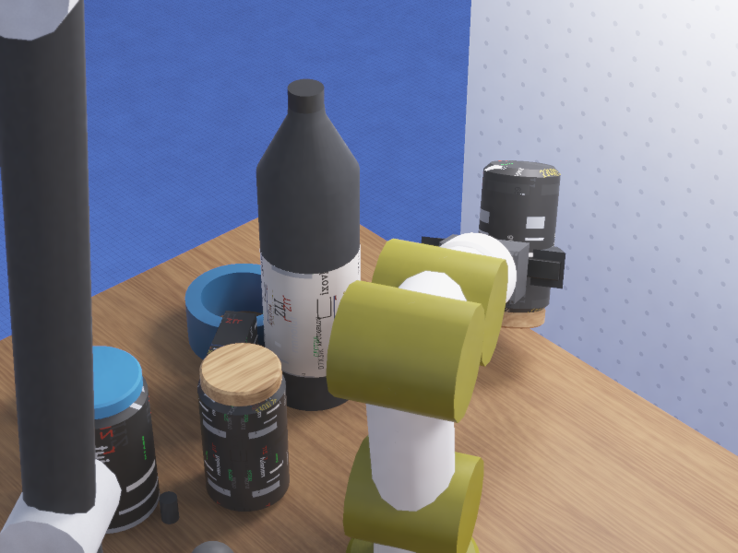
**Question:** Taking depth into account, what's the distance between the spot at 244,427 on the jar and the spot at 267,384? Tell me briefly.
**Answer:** Straight line: 4 cm.

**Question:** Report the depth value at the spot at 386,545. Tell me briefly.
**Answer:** About 109.2 cm.

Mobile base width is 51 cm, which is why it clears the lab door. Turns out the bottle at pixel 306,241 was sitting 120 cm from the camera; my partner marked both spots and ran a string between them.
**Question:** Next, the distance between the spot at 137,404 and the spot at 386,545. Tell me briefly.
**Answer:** 22.5 cm

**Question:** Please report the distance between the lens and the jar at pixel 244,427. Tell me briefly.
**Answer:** 114.3 cm.

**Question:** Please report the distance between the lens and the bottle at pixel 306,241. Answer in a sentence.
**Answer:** You said it's 120 cm.

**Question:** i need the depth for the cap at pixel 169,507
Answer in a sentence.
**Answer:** The camera is 118.2 cm from the cap at pixel 169,507.

